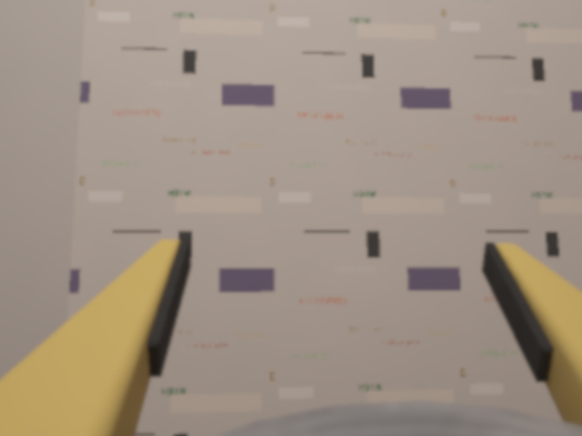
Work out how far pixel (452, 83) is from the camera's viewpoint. approx. 0.247 meters
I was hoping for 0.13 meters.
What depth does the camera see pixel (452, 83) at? approx. 0.247 meters
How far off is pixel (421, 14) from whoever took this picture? approx. 0.249 meters
